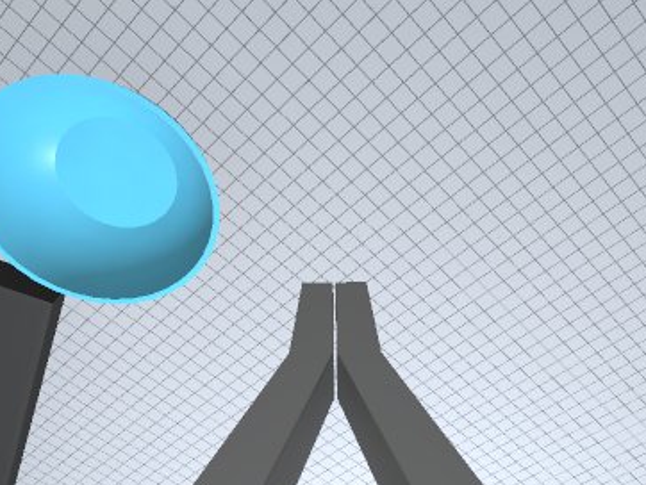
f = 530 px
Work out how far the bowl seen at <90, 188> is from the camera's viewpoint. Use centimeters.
26 cm

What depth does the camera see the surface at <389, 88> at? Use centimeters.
23.4 cm

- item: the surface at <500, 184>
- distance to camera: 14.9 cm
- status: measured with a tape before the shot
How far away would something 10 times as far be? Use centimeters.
149 cm

